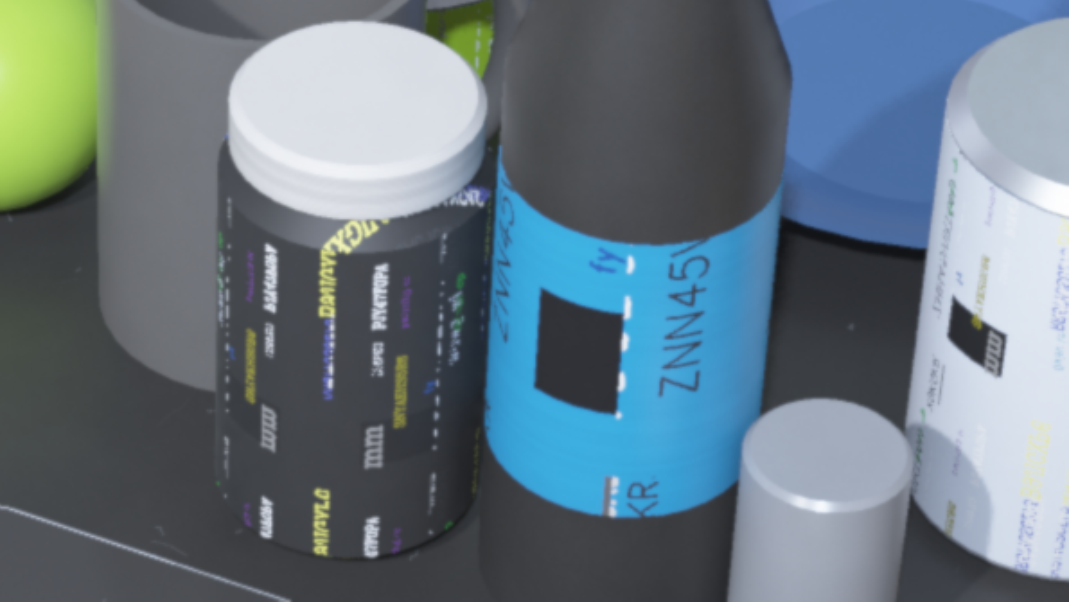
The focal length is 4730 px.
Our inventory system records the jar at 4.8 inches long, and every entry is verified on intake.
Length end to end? 4.8 inches
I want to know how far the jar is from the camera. 40 inches
